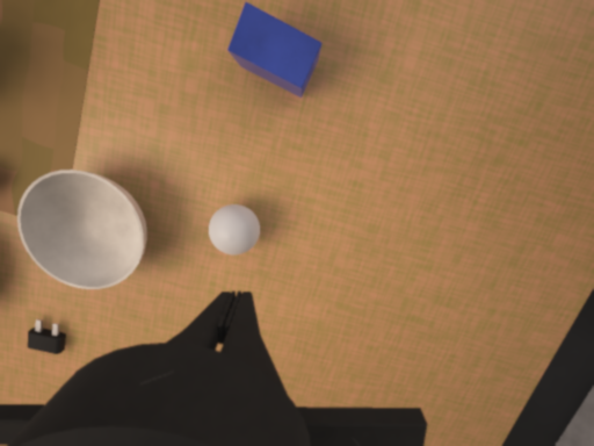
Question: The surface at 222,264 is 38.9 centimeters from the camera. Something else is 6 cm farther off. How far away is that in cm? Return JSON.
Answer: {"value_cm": 44.9}

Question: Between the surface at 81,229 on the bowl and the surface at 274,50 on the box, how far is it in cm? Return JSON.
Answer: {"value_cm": 30.7}

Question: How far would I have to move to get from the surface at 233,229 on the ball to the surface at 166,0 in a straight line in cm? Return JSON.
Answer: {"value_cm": 24.3}

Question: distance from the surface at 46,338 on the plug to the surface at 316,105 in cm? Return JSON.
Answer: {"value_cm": 45.3}

